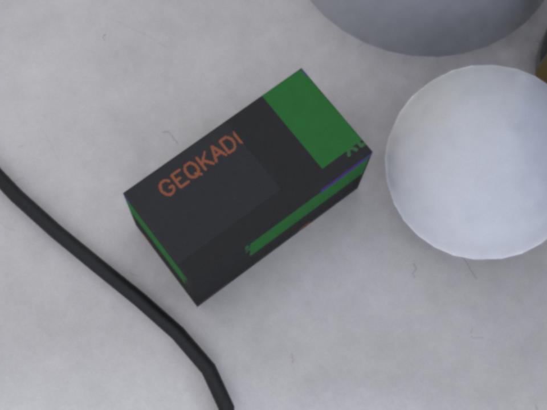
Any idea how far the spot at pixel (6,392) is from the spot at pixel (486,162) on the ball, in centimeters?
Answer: 18.3cm.
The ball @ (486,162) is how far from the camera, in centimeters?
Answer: 28.2cm.
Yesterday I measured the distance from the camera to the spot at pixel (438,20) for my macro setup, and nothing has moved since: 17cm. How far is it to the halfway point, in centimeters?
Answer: 8.5cm.
